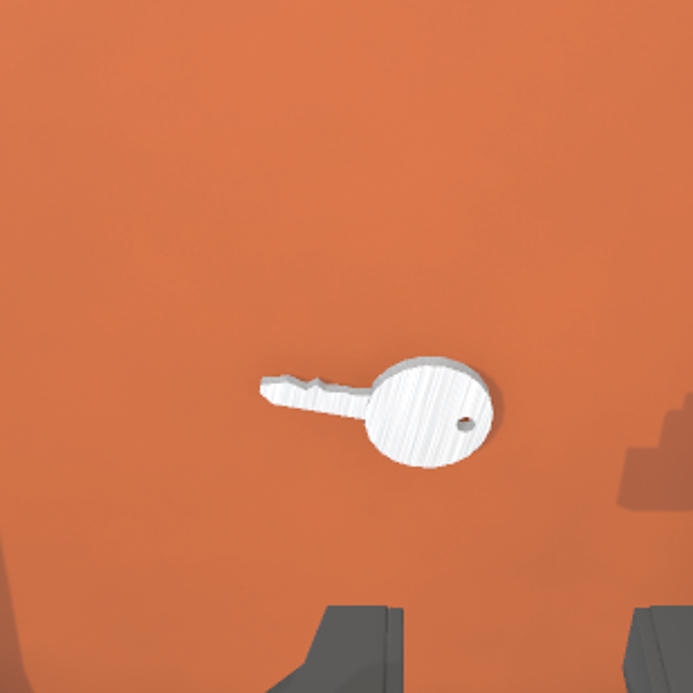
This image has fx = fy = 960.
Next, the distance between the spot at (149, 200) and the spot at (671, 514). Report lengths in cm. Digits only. 13.6
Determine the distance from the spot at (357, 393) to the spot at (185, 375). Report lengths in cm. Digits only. 3.5
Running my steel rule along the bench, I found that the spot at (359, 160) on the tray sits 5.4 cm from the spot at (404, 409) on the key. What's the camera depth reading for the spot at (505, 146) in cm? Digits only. 17.1
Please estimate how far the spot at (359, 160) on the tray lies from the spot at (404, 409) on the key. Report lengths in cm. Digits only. 5.4
